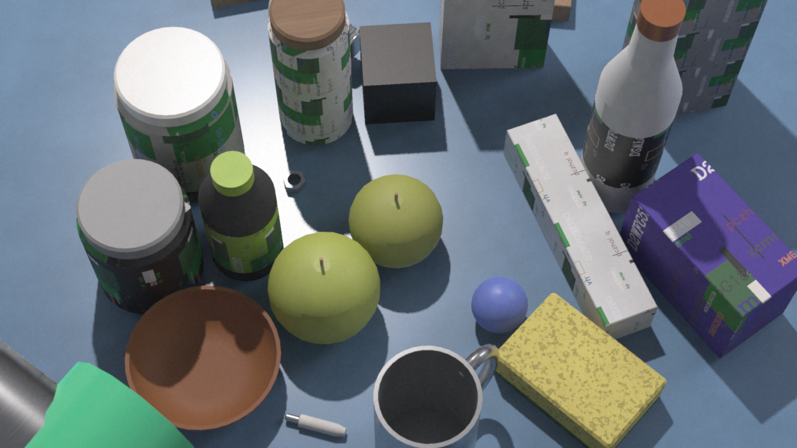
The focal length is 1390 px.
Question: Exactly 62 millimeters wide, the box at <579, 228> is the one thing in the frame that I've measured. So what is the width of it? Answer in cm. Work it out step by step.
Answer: Actual size = 6.2 cm (as stated)
So the width is 6.2 cm.
